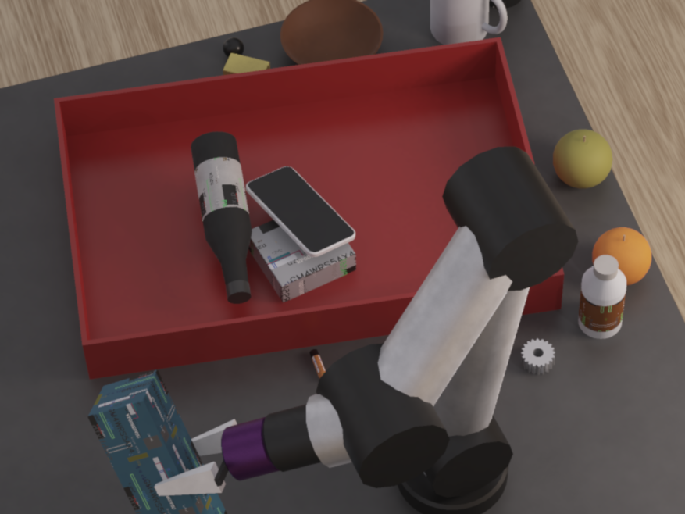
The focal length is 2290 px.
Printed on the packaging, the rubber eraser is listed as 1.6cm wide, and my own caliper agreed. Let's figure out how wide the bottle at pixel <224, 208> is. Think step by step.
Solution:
Distance from the camera ≈ 290.7 cm
Endpoints: (202, 221), (248, 214)
Size in pixels = √((248 − 202)² + (221 − 214)²) = 47 px
True size = distance from the camera × size in pixels / focal length = 290.7 × 47 / 2290 = 6.0 cm
